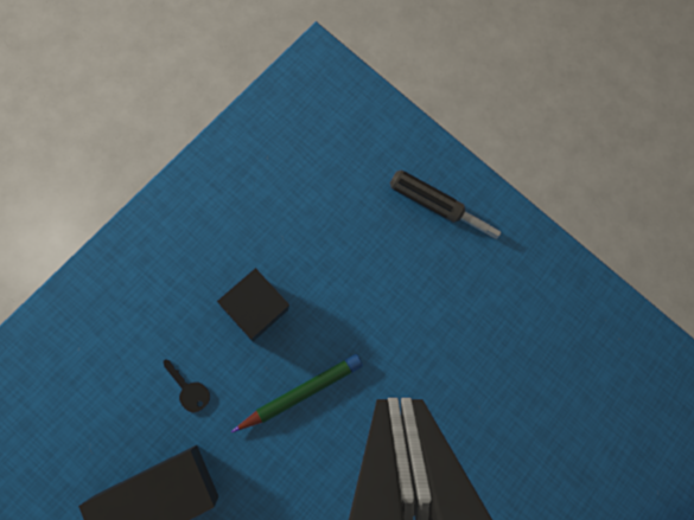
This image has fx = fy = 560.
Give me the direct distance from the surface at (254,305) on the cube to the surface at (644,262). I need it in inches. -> roughly 50.4 inches
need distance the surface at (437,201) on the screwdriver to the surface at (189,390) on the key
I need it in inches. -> roughly 8.7 inches
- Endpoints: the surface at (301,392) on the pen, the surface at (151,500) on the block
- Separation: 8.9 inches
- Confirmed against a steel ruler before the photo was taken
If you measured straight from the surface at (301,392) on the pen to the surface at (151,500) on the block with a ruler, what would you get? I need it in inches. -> 8.9 inches
